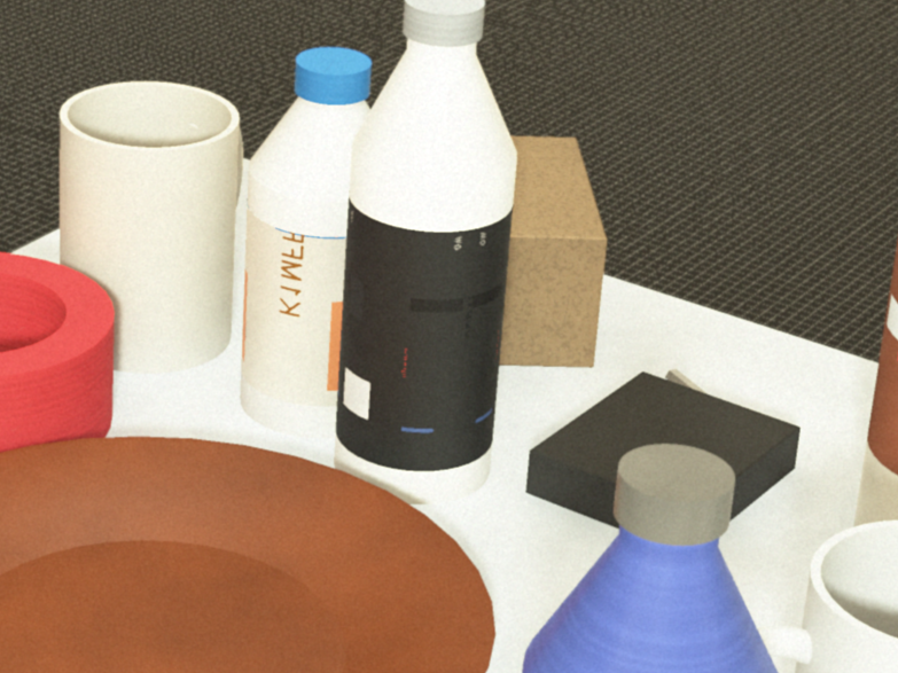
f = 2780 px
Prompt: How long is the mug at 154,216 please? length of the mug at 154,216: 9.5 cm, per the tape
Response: 9.5 cm.

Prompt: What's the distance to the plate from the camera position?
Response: Approximately 74.9 cm.

